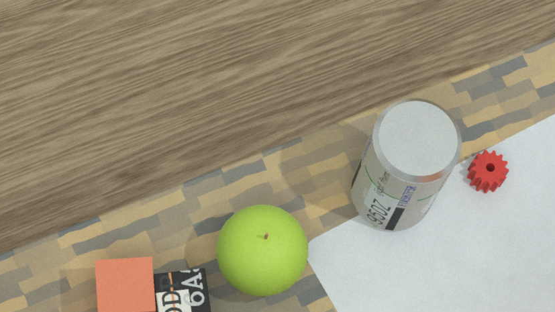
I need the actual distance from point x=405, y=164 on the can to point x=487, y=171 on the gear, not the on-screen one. About 13.8 cm, straight-line.
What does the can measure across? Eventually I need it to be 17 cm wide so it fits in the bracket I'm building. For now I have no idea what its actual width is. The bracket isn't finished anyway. It's about 6.3 cm across.
